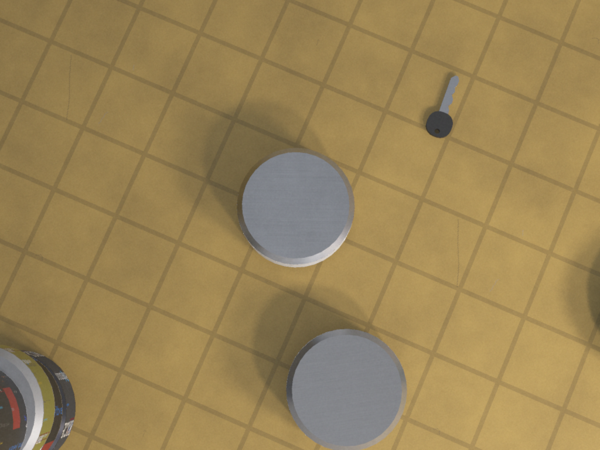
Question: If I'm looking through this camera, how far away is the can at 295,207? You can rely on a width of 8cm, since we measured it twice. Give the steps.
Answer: Physical size = 8.0 cm, as given
Endpoints: (243, 181), (347, 233)
Size in pixels = √((347 − 243)² + (233 − 181)²) = 116 px
Focal length ≈ 920 px
Depth = focal length × physical size / size in pixels = 920 × 8.0 / 116 = 63.4 cm
